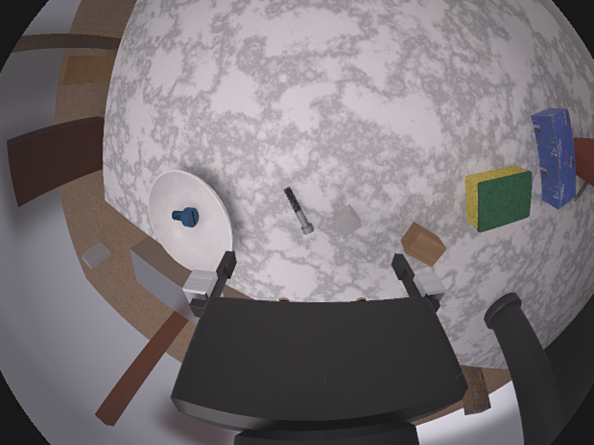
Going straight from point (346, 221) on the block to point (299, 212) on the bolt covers 6 cm.
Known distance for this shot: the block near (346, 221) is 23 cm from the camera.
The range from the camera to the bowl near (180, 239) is 32 cm.
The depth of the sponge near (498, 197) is 16 cm.
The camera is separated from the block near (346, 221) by 23 cm.
